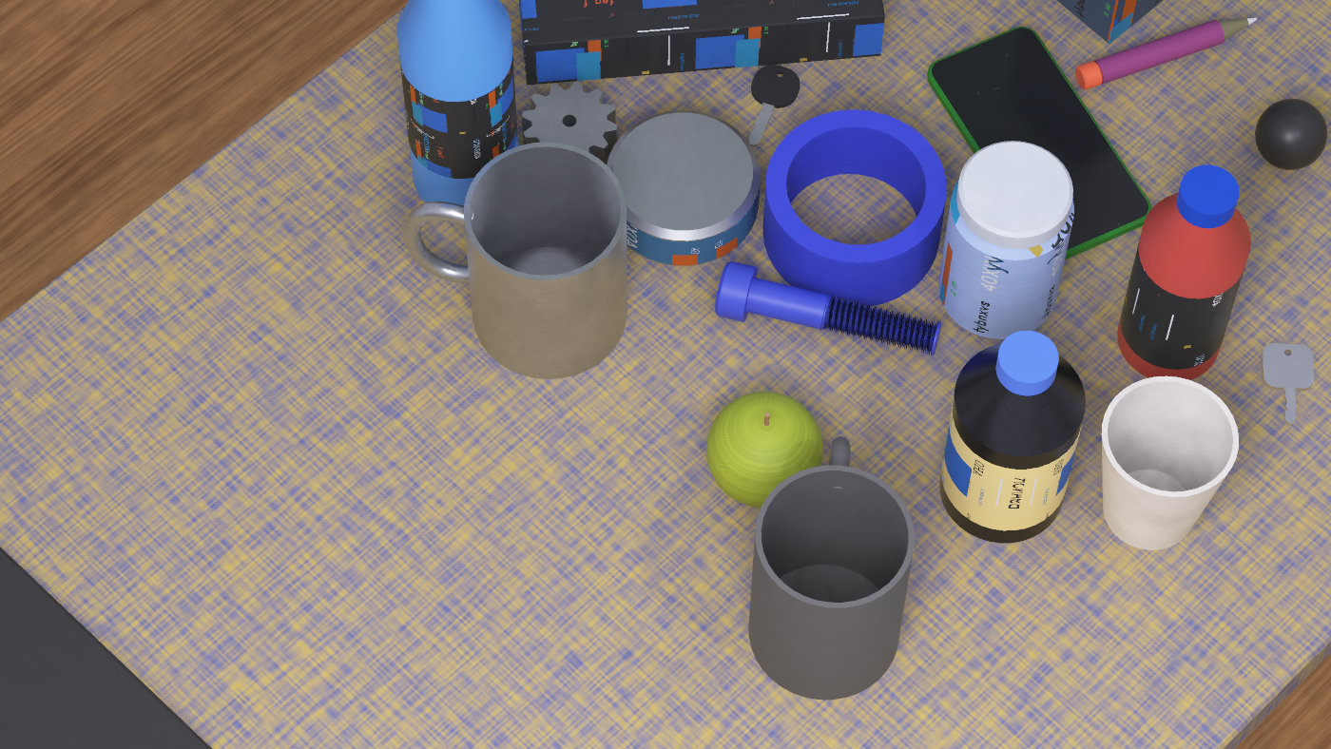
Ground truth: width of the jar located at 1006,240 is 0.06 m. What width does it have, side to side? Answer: I'll go with the given 0.06 m.
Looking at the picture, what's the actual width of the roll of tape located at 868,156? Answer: 0.09 m
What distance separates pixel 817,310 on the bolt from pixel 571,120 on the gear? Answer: Straight line: 0.17 m.
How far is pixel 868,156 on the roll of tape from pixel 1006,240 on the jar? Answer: It comes to 0.14 m.
